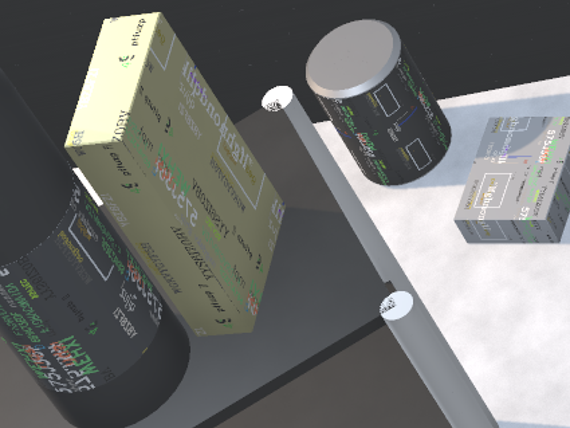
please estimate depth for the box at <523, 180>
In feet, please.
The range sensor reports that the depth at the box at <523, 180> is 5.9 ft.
5.9 ft.
